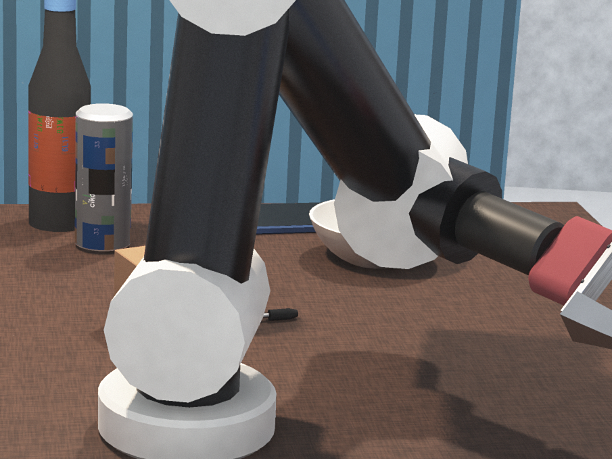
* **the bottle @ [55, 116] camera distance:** 1665 mm
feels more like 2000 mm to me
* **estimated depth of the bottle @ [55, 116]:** 1665 mm
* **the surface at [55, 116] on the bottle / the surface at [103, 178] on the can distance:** 91 mm
